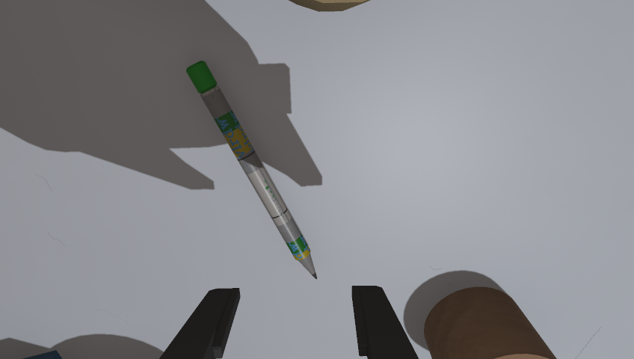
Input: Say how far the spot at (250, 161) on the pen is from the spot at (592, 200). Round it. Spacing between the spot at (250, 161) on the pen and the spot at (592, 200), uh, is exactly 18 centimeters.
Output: 18 centimeters.
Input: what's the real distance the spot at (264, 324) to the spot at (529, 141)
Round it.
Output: ~18 centimeters.
